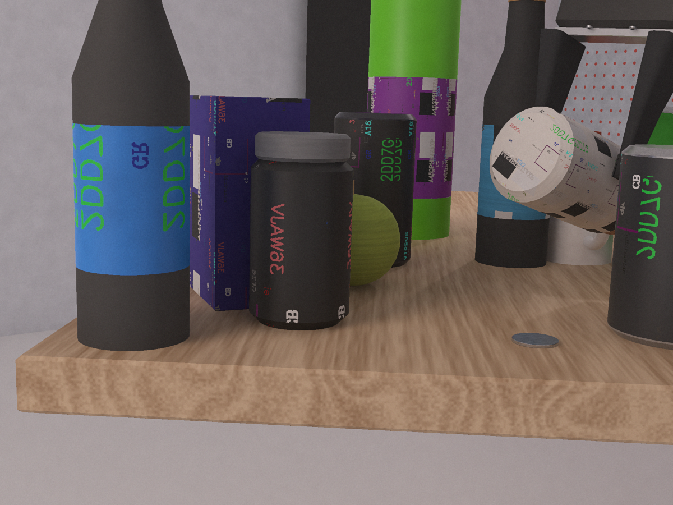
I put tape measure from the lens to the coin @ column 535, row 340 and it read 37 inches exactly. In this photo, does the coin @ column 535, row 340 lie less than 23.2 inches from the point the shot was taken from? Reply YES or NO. NO
